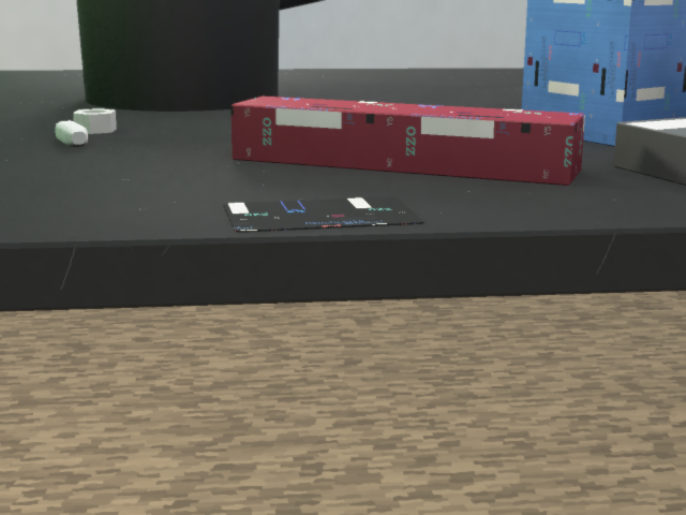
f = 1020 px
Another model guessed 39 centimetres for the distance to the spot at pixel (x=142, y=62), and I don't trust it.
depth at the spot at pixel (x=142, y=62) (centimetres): 80
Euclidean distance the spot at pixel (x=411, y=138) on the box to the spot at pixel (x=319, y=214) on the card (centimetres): 11.4
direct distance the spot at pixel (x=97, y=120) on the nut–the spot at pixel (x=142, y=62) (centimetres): 11.9
